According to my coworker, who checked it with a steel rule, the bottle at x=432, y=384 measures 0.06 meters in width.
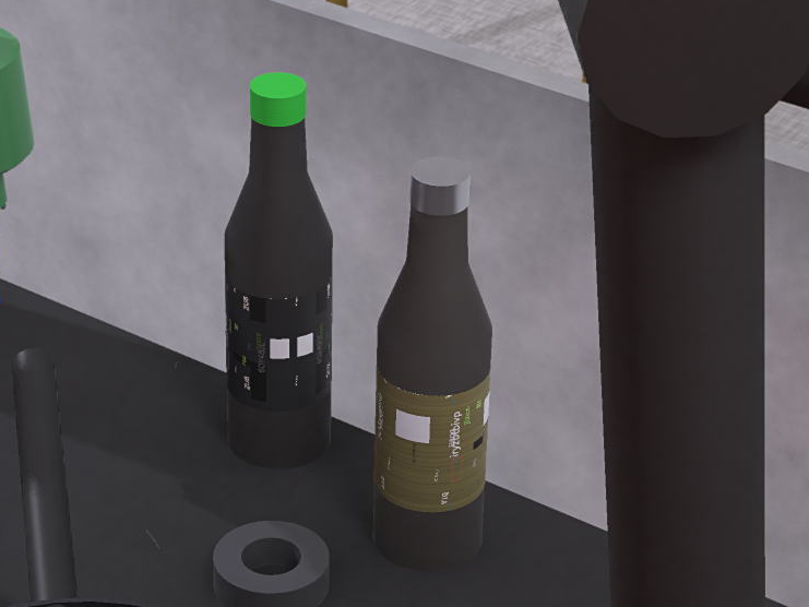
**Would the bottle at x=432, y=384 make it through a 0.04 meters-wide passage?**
nope

